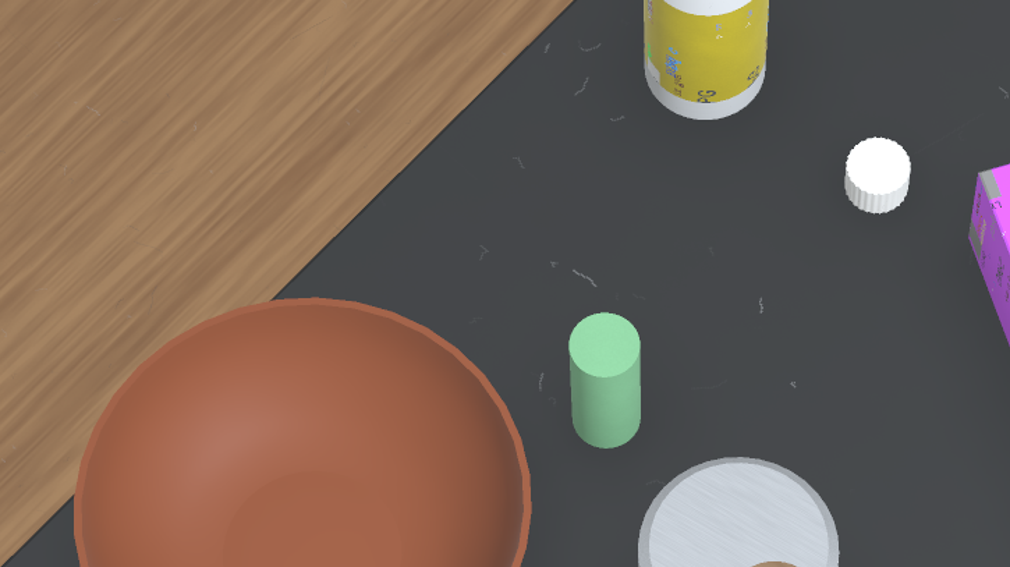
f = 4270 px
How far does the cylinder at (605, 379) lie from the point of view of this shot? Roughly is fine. Close to 1.6m.
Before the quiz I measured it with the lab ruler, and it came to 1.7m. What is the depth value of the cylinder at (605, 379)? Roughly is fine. The stated value is 1.7m.
